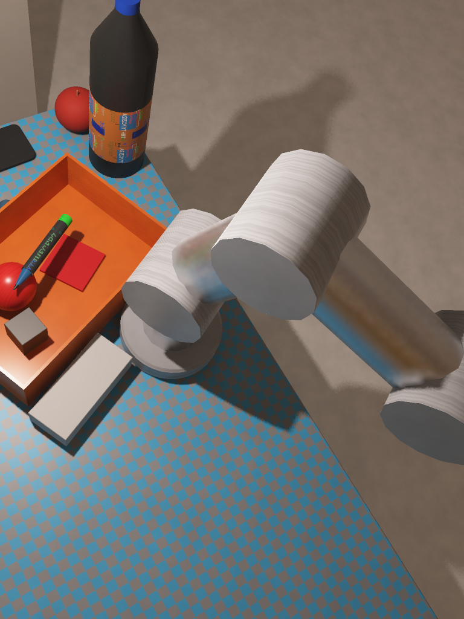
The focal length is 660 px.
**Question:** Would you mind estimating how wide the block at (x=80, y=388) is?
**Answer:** ~63 millimetres

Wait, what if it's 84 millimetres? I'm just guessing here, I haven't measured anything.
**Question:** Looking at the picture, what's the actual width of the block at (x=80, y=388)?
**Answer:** ~63 millimetres

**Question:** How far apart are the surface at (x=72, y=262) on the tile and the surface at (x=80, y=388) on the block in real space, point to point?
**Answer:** ~202 millimetres

